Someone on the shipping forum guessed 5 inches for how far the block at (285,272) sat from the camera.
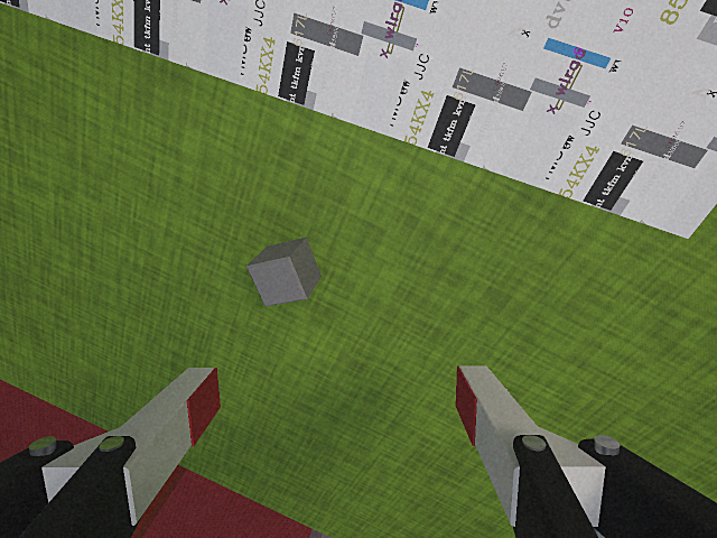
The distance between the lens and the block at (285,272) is 6 inches.
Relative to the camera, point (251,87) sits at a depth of 5 inches.
